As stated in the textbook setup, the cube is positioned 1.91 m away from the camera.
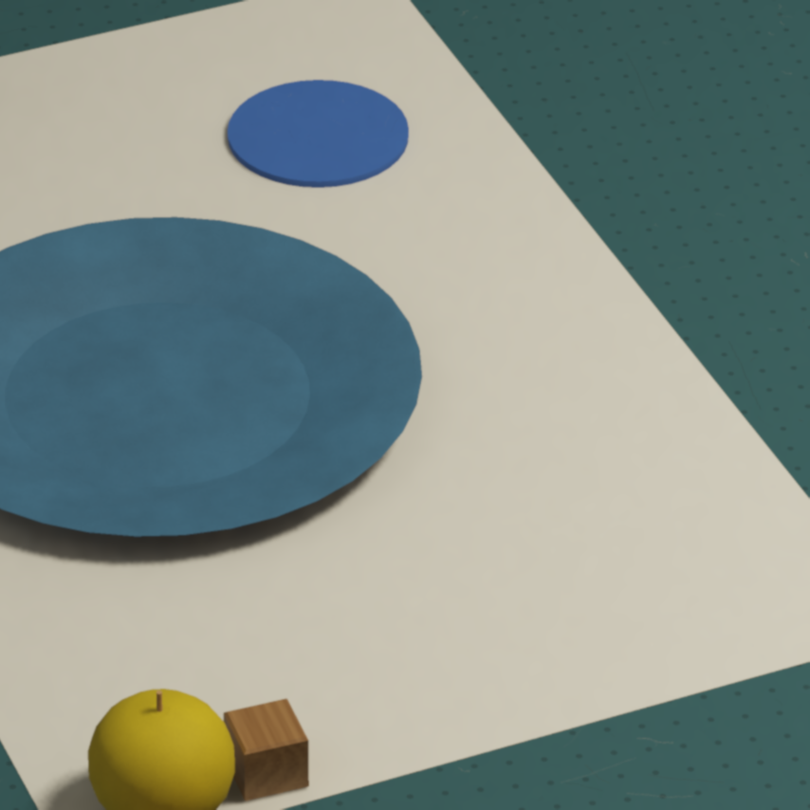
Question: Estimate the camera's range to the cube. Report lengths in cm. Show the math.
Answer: Depth ≈ 191.0 cm (as stated)
So the depth is 191.0 cm.
